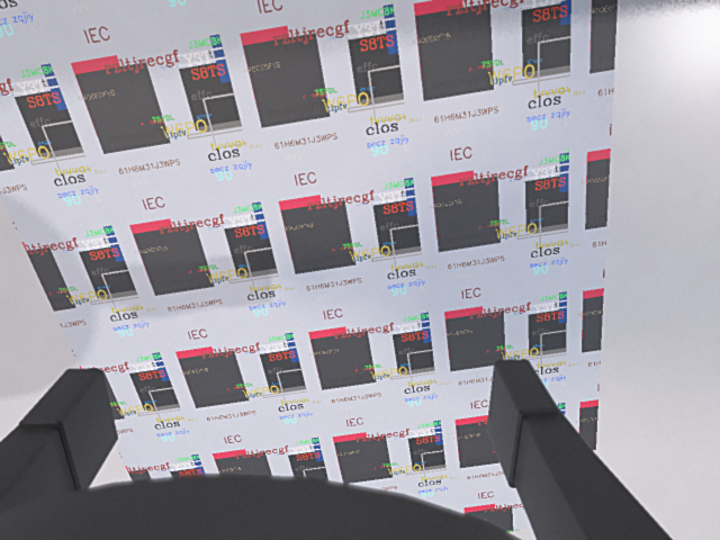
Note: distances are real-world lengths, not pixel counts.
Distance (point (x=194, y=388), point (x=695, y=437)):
22.2 cm.
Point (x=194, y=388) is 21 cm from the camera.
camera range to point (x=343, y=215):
18.1 cm.
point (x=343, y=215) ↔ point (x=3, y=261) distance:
12.6 cm.
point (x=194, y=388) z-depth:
21 cm.
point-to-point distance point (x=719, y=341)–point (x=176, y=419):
23 cm.
